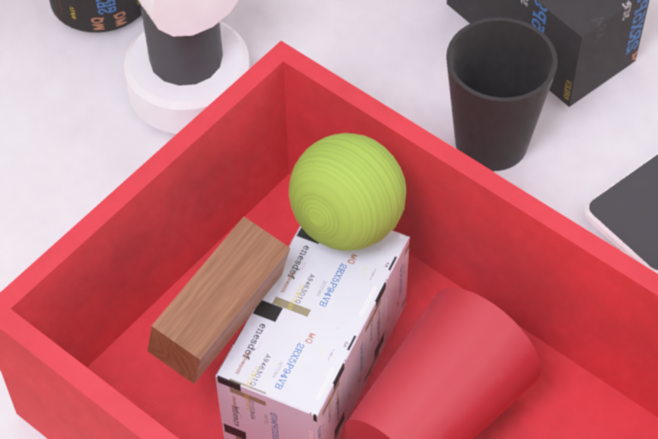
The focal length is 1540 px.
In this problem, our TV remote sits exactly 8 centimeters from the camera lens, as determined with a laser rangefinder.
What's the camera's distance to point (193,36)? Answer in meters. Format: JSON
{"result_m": 1.028}
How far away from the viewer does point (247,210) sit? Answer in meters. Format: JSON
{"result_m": 1.039}
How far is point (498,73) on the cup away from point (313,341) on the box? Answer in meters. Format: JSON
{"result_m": 0.27}
